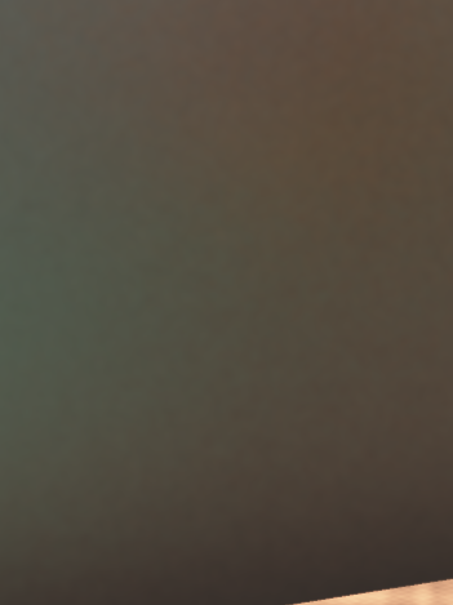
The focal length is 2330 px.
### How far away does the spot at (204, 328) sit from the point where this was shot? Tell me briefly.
It's roughly 232 millimeters from the lens.

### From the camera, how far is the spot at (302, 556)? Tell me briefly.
It's 241 millimeters away.

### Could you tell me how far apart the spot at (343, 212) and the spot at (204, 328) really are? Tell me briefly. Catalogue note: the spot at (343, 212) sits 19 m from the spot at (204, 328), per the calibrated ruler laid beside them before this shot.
About 19 millimeters, going by the photo. Is 19 m a typo?

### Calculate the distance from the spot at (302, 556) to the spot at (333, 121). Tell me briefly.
The distance is about 45 millimeters.

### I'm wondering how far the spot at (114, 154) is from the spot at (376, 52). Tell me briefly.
Roughly 30 millimeters.

